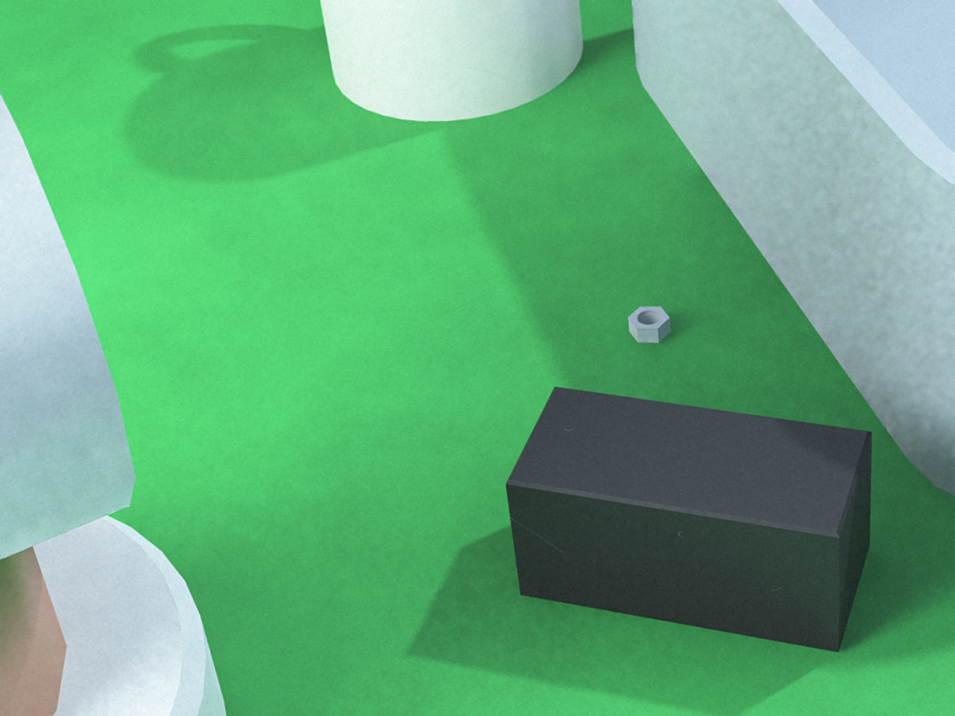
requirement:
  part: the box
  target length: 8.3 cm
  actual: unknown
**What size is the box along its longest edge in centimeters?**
8.4 cm

